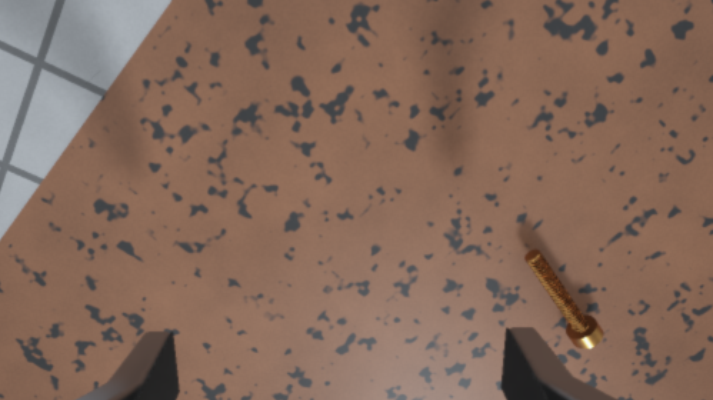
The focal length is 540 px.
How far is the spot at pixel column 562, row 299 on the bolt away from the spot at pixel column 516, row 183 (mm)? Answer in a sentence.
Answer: The vector from the spot at pixel column 562, row 299 on the bolt to the spot at pixel column 516, row 183 has a length of 44 millimeters.
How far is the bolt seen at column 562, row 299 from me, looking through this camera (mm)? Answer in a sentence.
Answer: The depth of the bolt seen at column 562, row 299 is 191 millimeters.
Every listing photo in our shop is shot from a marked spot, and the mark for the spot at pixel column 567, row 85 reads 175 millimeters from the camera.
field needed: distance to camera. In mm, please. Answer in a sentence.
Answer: The camera is separated from the spot at pixel column 567, row 85 by 175 millimeters.
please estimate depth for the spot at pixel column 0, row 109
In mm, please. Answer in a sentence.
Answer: The distance from the camera to the spot at pixel column 0, row 109 is 168 millimeters.
